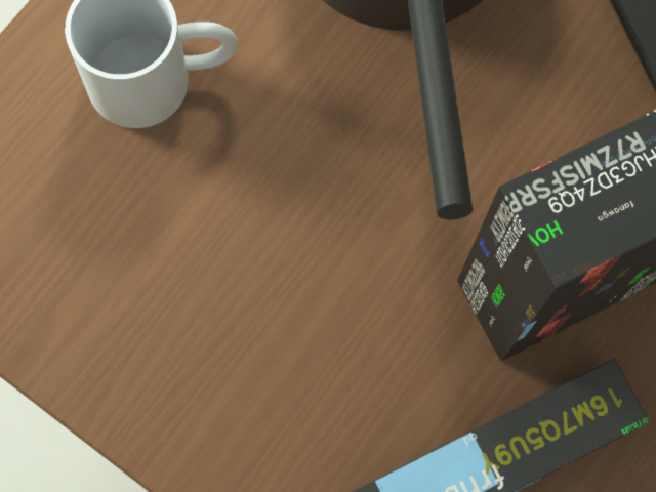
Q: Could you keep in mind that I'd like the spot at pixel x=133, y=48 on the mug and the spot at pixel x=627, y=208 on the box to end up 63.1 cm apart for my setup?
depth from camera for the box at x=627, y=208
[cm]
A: 74.2 cm.
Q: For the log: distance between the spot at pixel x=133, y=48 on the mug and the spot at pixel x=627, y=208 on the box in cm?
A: 39.9 cm.
